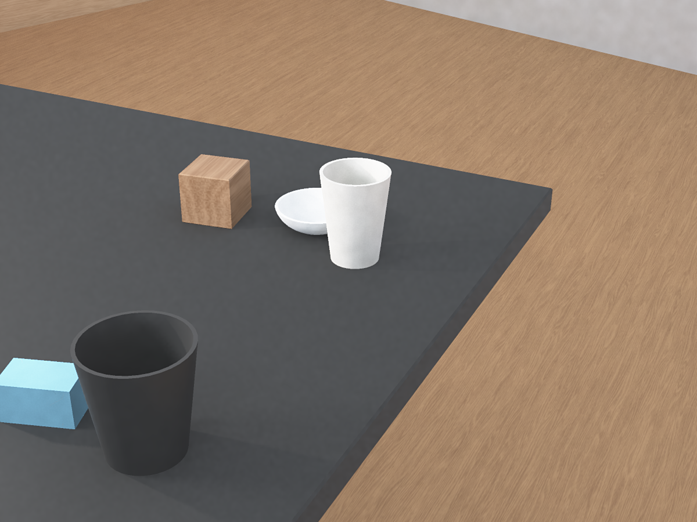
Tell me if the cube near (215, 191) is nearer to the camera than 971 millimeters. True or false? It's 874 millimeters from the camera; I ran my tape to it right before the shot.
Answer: True
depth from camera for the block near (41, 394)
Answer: 631 millimeters
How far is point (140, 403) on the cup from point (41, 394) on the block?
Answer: 97 millimeters
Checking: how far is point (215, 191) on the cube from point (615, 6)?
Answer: 2878 millimeters
